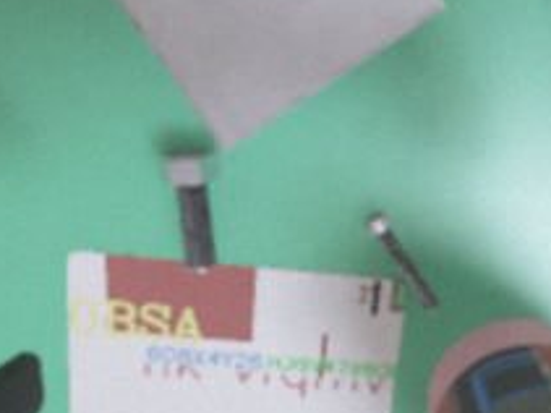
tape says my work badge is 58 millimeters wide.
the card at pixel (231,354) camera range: 210 millimeters
